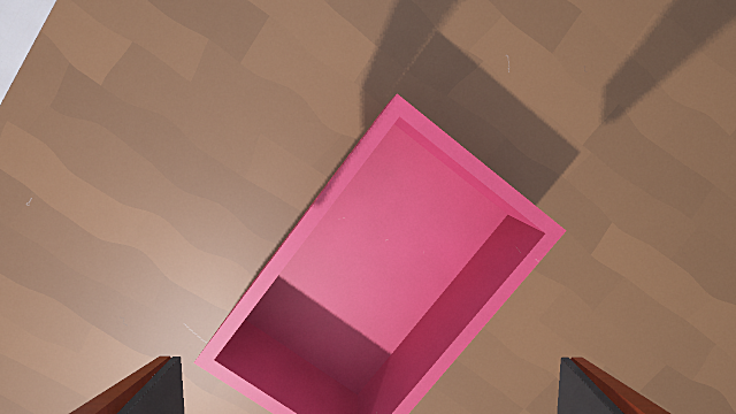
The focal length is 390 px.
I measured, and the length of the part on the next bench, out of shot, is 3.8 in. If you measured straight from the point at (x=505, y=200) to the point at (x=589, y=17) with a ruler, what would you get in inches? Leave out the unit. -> 4
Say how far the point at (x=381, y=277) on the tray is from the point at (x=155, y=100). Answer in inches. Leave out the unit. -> 5.3
